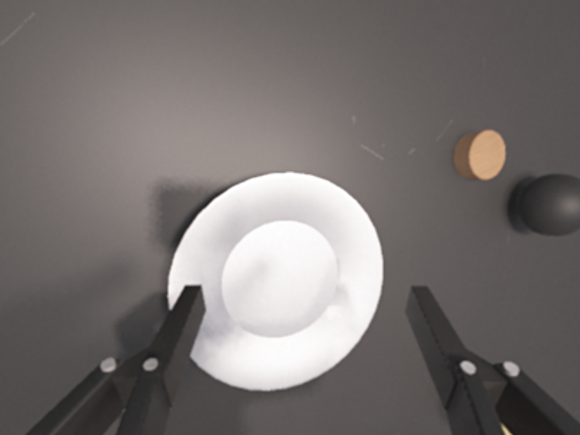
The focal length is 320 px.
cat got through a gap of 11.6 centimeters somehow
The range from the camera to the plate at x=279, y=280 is 27.6 centimeters.
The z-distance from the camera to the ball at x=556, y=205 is 30.8 centimeters.
